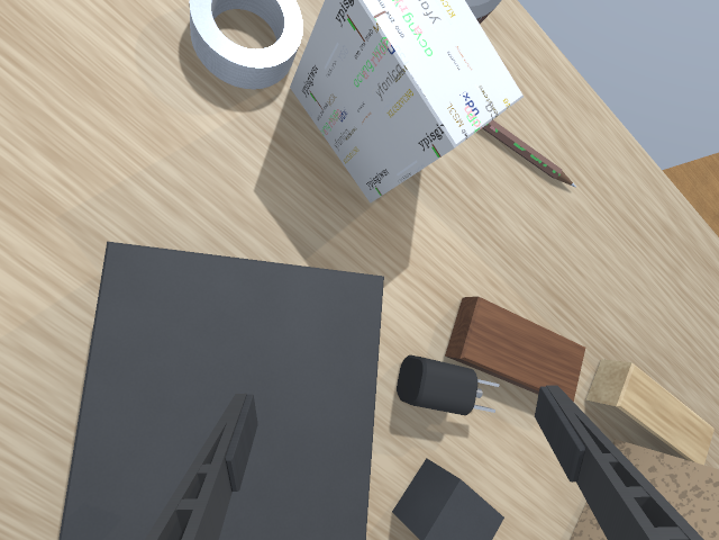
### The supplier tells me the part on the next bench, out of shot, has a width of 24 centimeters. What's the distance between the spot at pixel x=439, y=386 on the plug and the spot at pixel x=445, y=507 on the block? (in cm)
5.2

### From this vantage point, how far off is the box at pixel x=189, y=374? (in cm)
14.5

